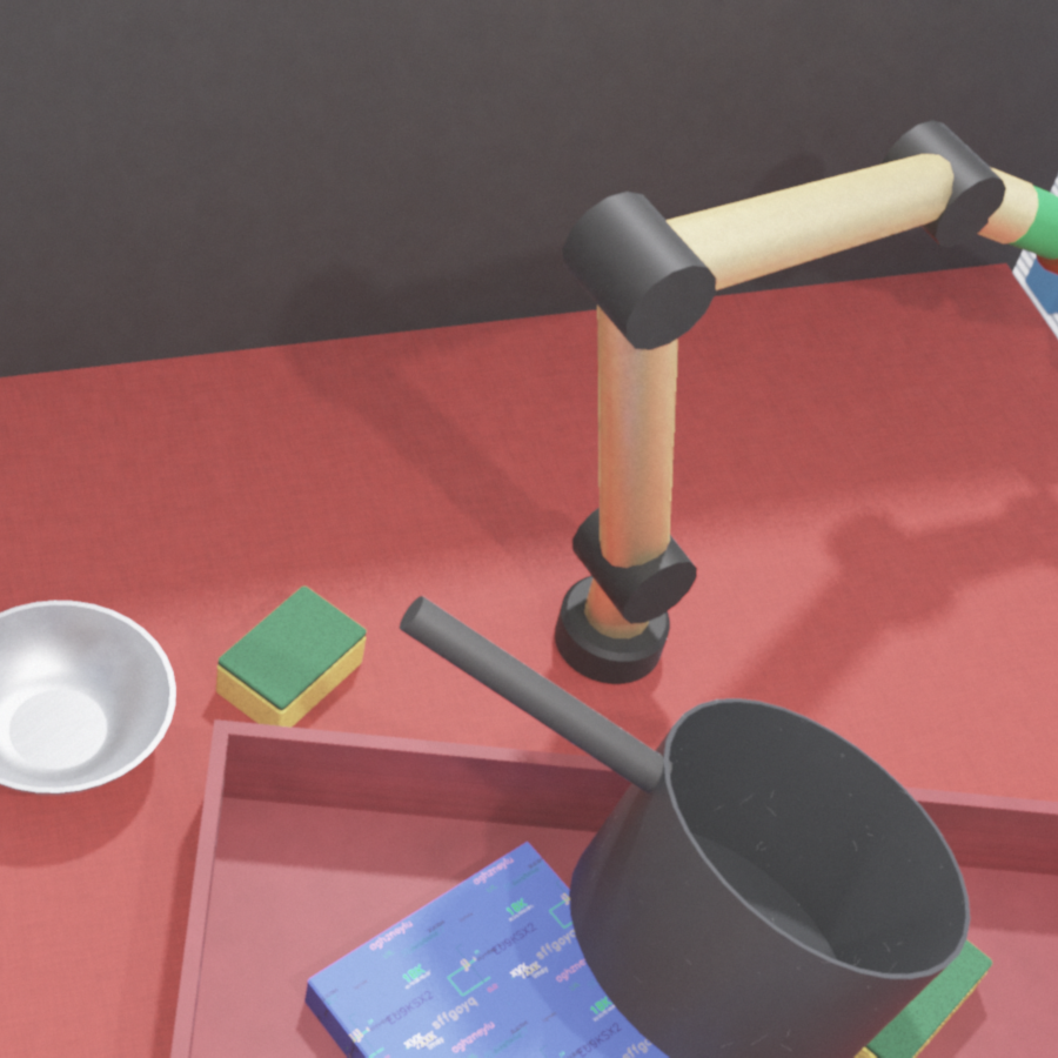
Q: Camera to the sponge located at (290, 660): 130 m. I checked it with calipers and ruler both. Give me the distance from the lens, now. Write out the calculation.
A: 130 m can't be right, so I'll go by the picture.
Actual size ≈ 6.5 cm
Edges: (258, 624), (324, 696)
Size in the image = √((324 - 258)² + (696 - 624)²) = 98 px
Focal length ≈ 1940 px
Depth = focal length × actual size / size in the image = 1940 × 6.5 / 98 = 128.7 cm
